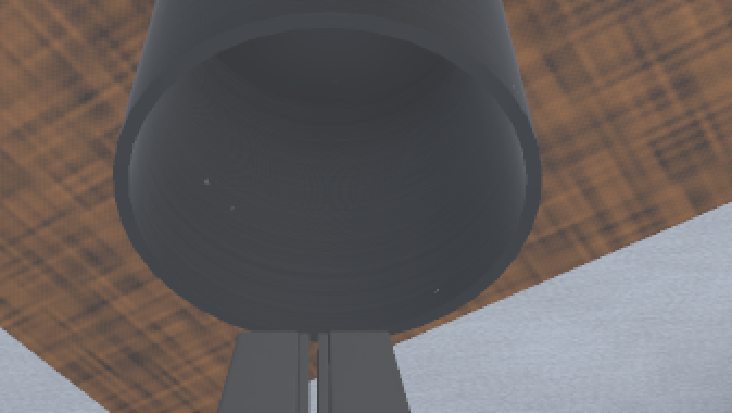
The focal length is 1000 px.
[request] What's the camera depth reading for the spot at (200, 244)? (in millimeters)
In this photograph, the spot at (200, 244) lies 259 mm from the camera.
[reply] 259 mm
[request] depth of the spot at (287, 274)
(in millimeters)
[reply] roughly 270 mm
